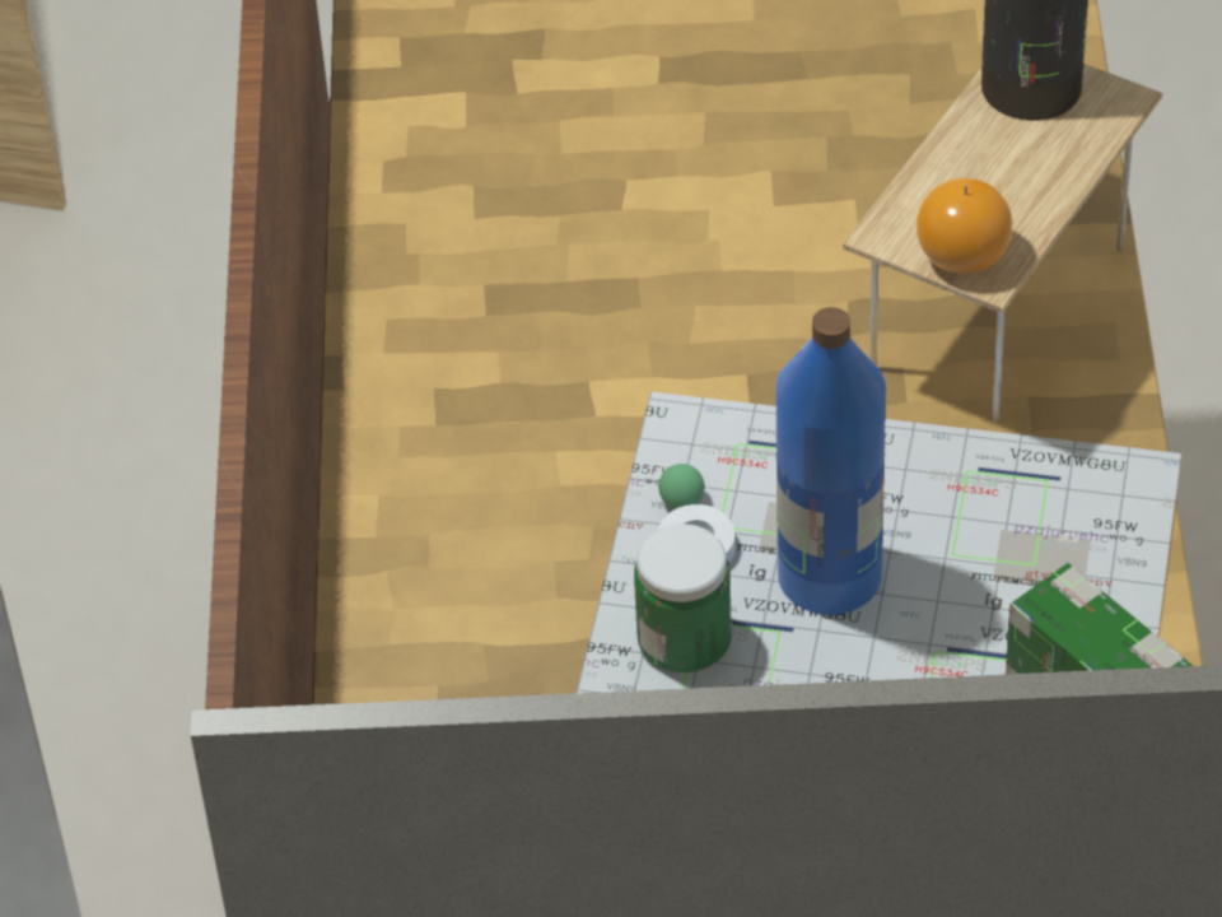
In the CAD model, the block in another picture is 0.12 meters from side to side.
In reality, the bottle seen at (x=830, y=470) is 0.09 meters wide.
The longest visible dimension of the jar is 0.12 meters.
